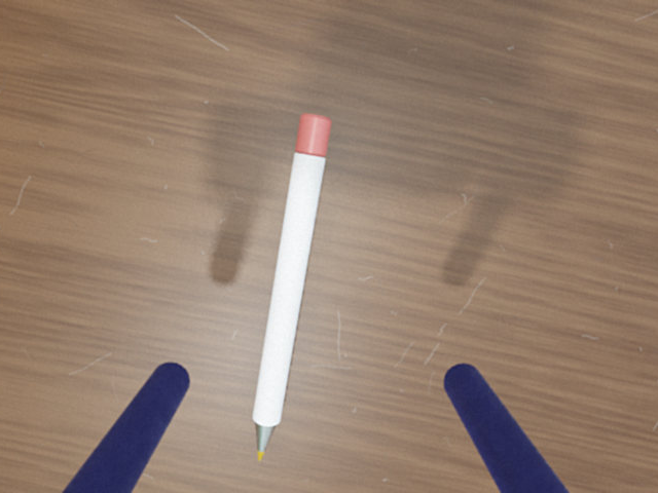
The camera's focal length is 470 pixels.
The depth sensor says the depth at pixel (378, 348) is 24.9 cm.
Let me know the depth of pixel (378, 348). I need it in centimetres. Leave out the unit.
24.9
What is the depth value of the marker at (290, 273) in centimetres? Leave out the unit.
22.5
